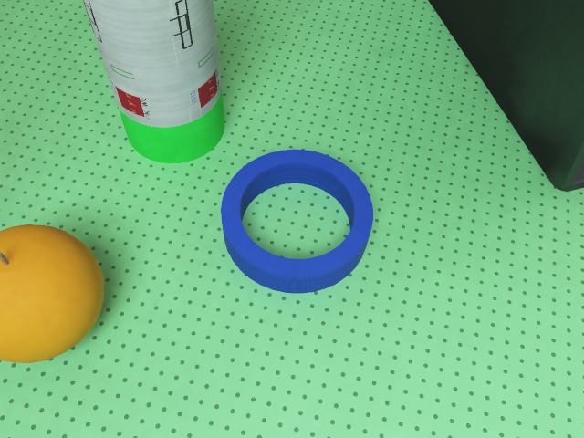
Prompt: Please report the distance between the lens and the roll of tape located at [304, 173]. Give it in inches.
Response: 15.5 inches

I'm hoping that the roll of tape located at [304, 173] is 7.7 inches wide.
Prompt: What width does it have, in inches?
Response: 3.9 inches

